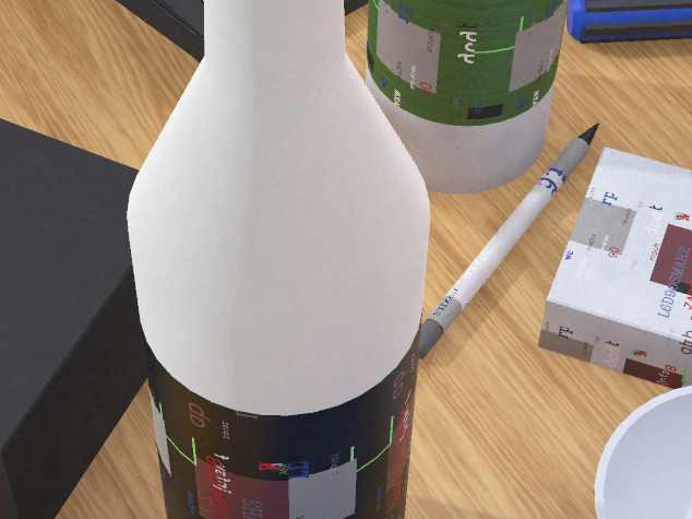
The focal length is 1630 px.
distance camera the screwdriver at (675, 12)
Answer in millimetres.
700
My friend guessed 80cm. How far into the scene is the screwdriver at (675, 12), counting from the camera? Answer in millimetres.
700
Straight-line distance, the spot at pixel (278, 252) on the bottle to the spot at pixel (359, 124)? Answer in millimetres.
35
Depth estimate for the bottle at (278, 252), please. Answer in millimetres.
374
